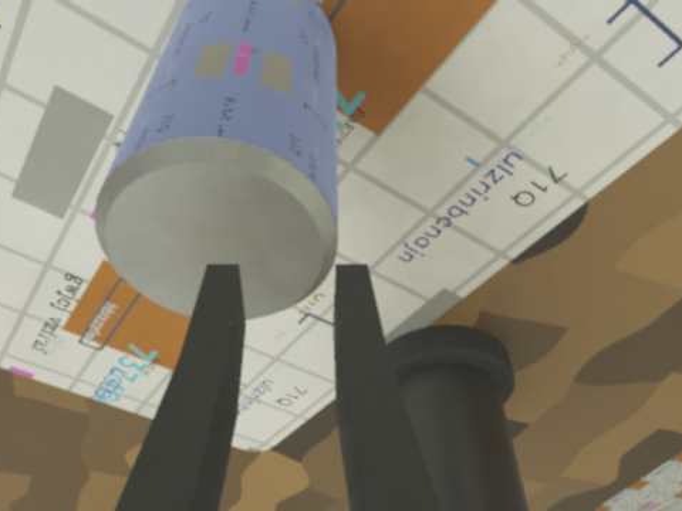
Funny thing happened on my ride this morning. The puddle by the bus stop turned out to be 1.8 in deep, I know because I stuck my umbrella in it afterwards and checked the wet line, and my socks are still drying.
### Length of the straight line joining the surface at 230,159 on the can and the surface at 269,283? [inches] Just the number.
1.6

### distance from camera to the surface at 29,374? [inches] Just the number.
15.9

